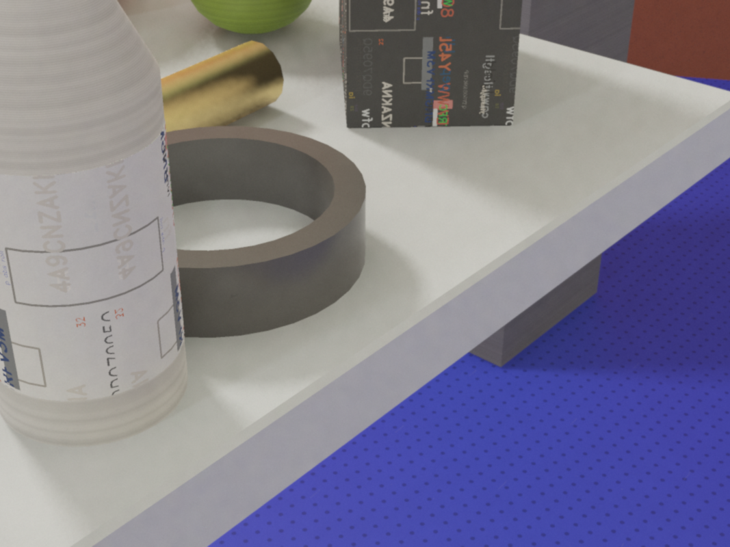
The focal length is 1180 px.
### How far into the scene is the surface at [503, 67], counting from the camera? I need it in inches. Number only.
18

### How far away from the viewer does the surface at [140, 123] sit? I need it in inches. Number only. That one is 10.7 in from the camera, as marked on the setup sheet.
10.7

